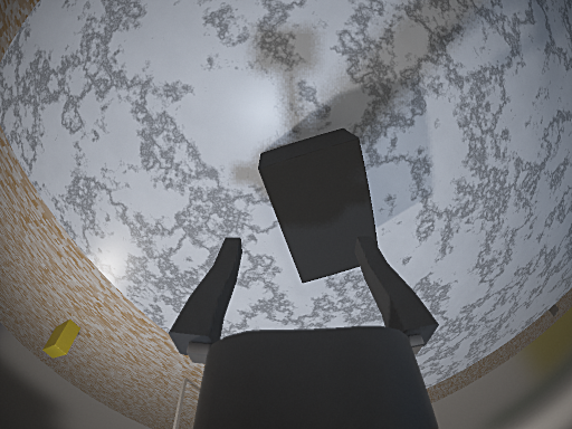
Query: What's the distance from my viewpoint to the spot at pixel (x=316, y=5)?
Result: 18 cm.
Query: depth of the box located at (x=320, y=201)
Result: 21.8 cm.
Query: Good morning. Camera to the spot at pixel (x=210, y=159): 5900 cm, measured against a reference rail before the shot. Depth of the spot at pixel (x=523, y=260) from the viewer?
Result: 35.5 cm.
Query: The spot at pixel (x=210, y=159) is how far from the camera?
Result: Roughly 24.8 cm. The 5900 cm figure must have the wrong number or unit.
